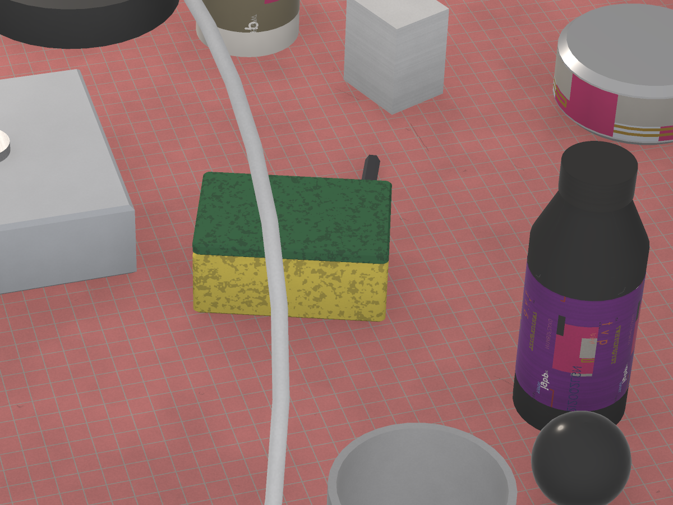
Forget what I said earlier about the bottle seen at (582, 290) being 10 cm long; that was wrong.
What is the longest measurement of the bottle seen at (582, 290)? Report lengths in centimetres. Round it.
12 cm

